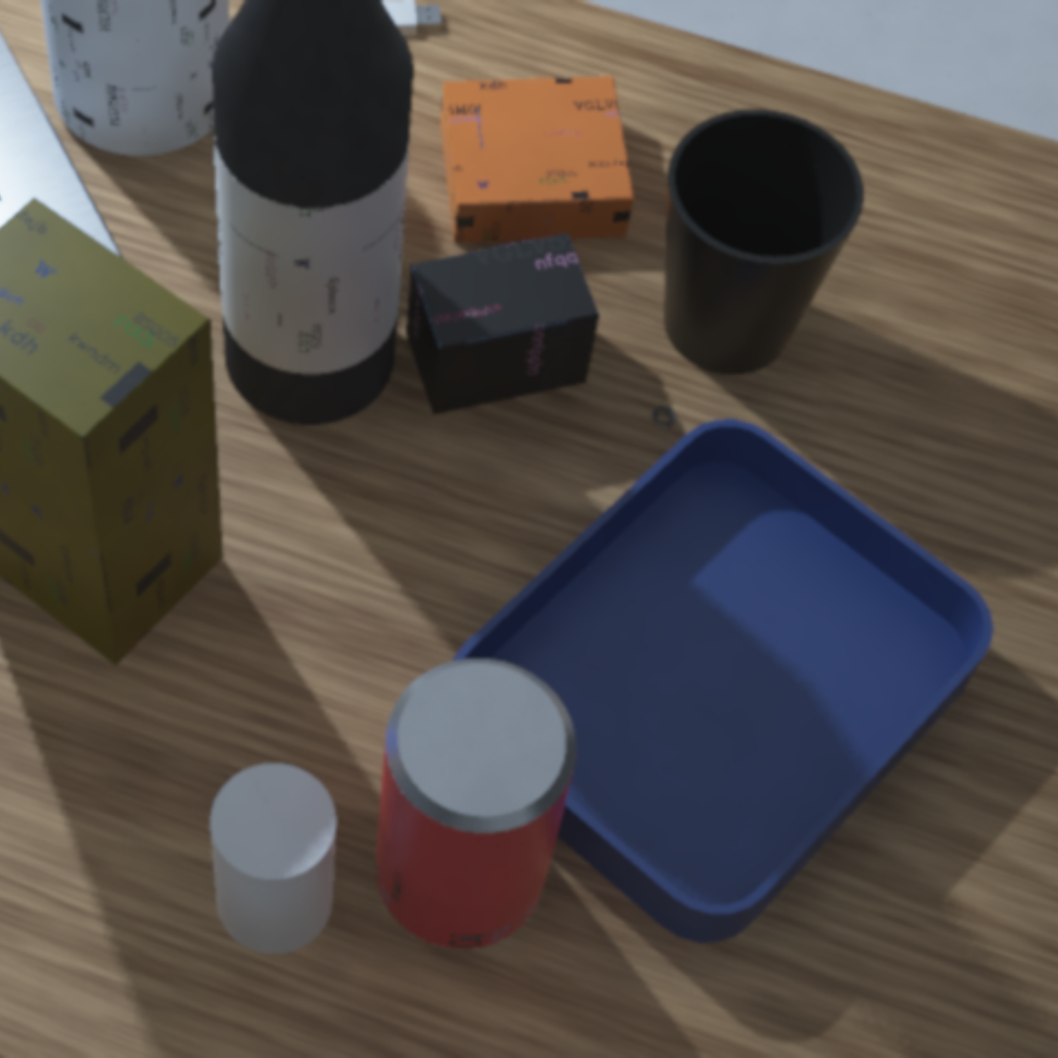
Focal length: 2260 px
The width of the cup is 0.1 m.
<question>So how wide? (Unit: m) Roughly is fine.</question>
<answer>0.1 m</answer>
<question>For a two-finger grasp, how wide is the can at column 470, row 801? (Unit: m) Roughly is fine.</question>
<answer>about 0.08 m</answer>
